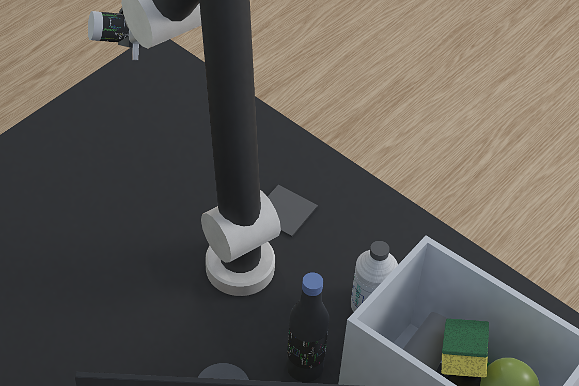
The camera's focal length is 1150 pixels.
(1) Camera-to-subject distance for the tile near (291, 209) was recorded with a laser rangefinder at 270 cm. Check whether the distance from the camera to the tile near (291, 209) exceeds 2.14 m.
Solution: Yes
